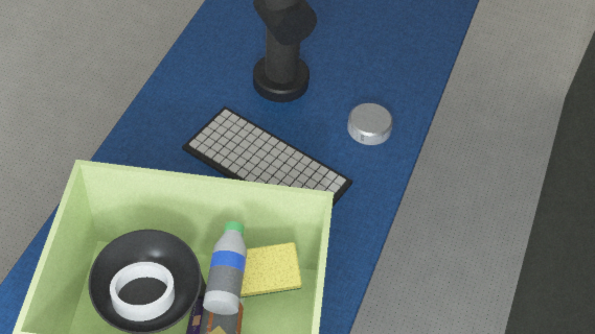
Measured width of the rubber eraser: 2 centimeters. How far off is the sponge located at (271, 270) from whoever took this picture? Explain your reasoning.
Real span ≈ 8.2 cm
Endpoints: (243, 273), (298, 265)
Span in pixels = √((298 − 243)² + (273 − 265)²) = 56 px
Focal length ≈ 830 px
Distance from the camera = focal length × real span / span in pixels = 830 × 8.2 / 56 = 121.5 cm
